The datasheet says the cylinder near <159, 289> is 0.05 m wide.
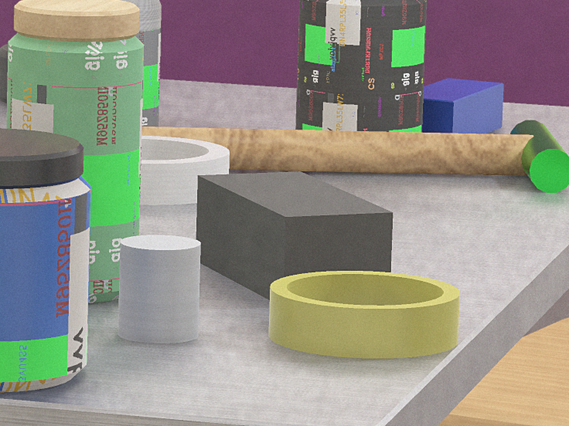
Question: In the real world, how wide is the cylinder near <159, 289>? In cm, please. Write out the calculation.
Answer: Real size: about 5.0 cm (as stated)
Answer: 5.0 cm
